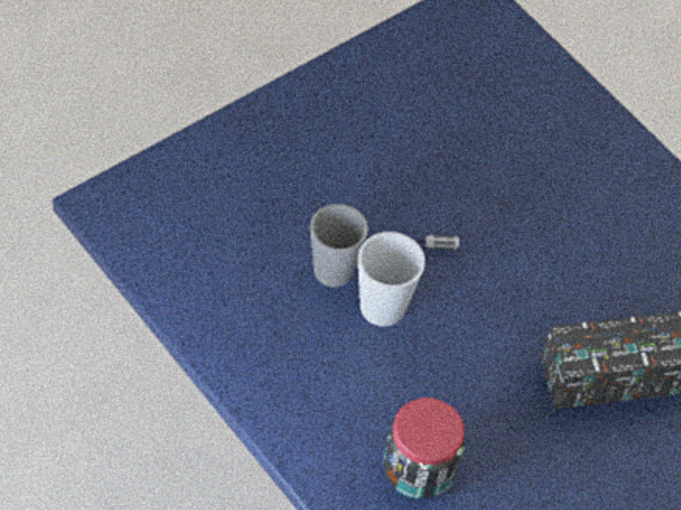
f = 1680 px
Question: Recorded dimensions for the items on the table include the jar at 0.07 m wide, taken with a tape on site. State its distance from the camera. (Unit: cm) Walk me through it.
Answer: Actual size: about 7.0 cm (given)
Endpoints: (387, 440), (460, 456)
Size in pixels = sqrt((460 - 387)^2 + (456 - 440)^2) = 75 px
Distance from the camera = focal length * actual size / size in pixels = 1680 * 7.0 / 75 = 156.8 cm
